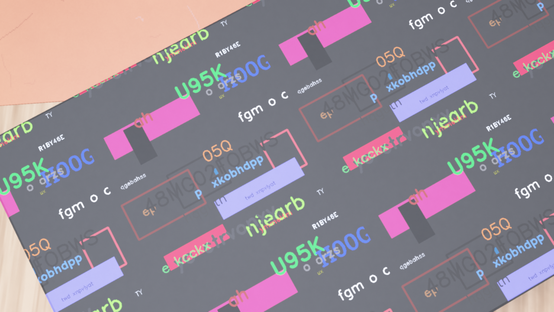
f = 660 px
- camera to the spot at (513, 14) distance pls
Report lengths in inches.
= 8.2
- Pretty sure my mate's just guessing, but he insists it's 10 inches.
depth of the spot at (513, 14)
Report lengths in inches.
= 8.2
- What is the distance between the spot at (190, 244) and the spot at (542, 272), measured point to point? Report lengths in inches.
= 4.1
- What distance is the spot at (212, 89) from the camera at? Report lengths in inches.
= 8
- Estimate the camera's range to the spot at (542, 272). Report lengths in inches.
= 7.6
